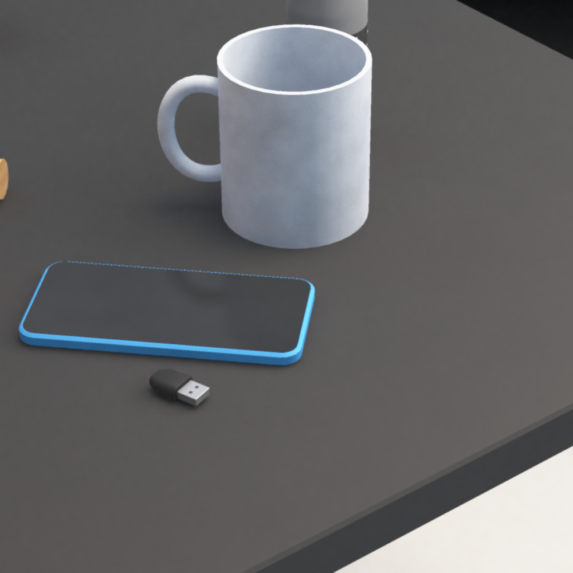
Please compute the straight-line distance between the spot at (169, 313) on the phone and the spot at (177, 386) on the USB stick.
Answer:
2.7 in
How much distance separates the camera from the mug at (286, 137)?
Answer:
38.3 in
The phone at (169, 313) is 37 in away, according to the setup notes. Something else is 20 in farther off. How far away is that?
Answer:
57 in
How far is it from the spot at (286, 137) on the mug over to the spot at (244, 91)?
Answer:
1.4 in
